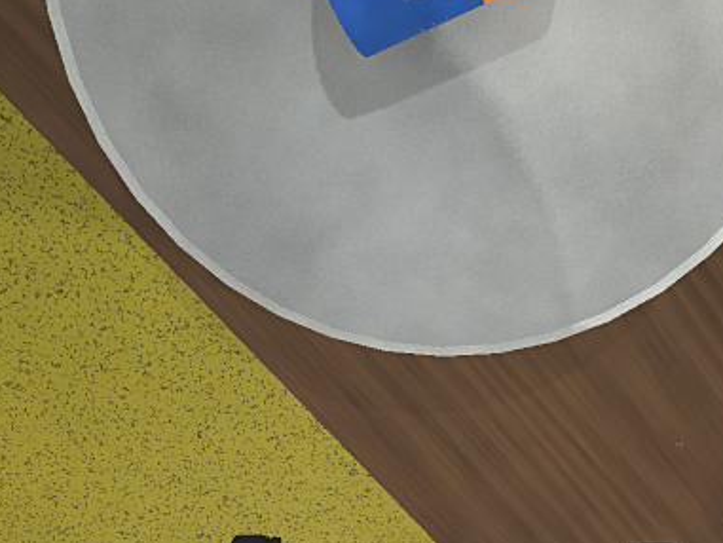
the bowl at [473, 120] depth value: 8.9 in
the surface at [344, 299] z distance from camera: 8.4 in
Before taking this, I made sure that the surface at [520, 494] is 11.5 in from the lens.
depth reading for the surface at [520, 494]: 11.5 in
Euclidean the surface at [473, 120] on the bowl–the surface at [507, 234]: 1.5 in
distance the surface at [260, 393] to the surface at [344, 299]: 3.6 in
